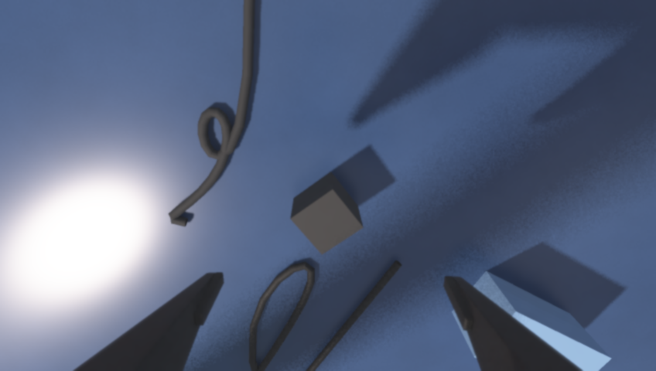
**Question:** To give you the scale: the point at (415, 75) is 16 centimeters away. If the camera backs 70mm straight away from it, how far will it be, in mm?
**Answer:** Going by the figure you gave, it's 230mm.

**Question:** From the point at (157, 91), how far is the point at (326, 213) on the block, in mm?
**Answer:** I get 92mm.

